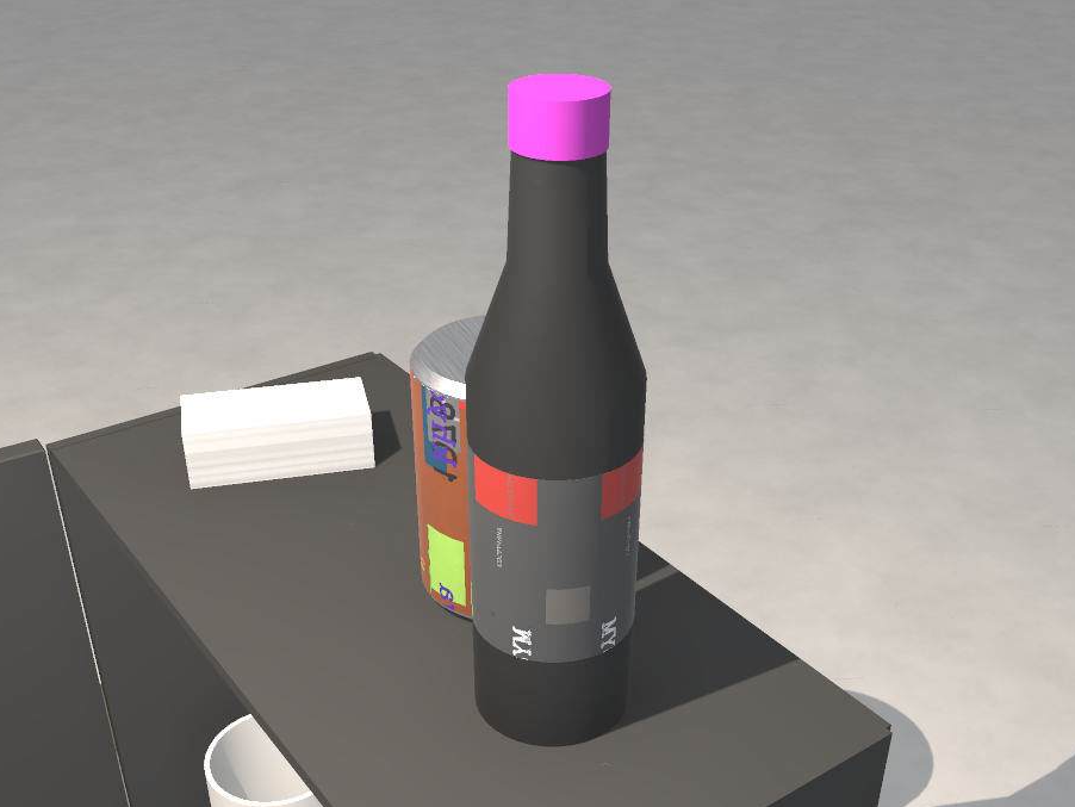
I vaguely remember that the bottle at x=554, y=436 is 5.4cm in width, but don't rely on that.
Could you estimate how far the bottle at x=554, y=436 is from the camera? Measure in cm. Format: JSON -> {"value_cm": 40.7}
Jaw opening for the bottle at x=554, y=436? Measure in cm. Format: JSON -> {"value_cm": 5.8}
